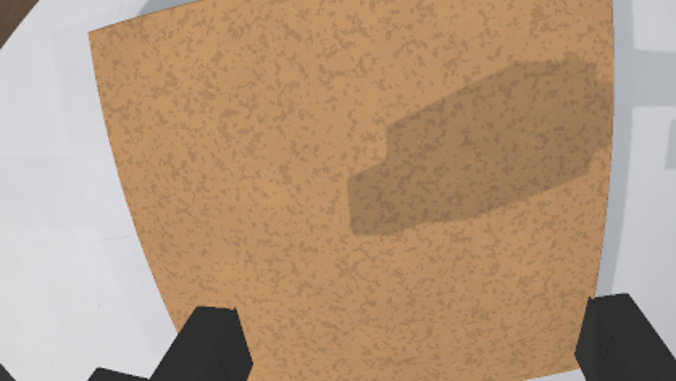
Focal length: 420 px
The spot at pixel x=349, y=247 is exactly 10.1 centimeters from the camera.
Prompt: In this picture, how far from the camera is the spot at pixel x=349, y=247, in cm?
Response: 10.1 centimeters

